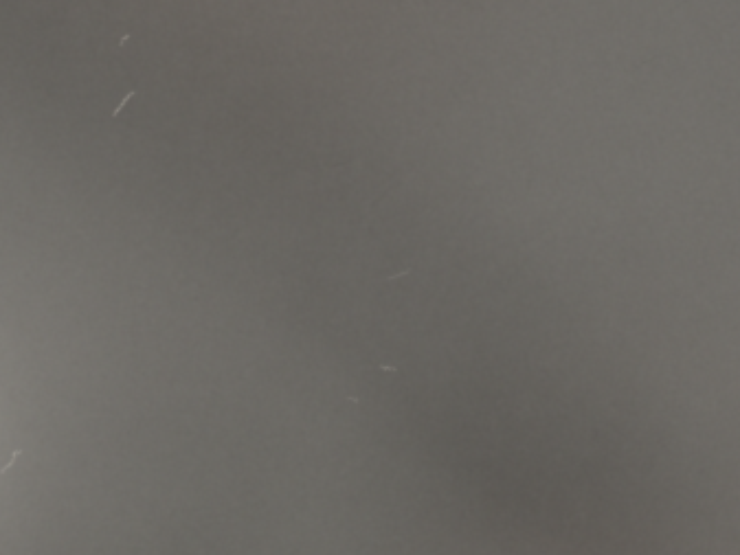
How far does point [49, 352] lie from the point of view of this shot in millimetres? 240 mm
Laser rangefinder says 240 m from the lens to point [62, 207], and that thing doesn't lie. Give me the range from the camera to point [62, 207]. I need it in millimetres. 240 m can't be right. It looks like about 241 mm.
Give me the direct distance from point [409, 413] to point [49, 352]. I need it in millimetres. 89 mm
